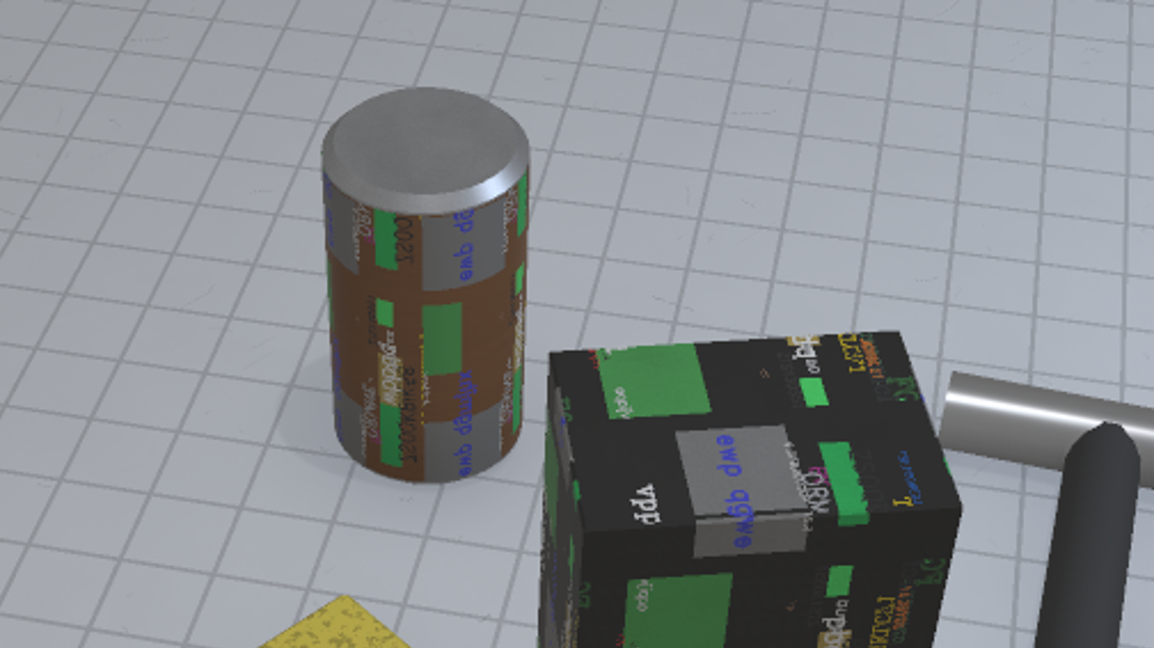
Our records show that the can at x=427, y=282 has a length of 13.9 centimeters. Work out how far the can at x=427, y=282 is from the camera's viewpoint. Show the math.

Physical size = 13.9 cm, as given
Edge pixels: (425, 88), (425, 484)
Size in pixels = 484 - 88 = 396 px
Focal length ~ 2280 px
Distance = focal length * physical size / size in pixels = 2280 * 13.9 / 396 = 80.0 cm
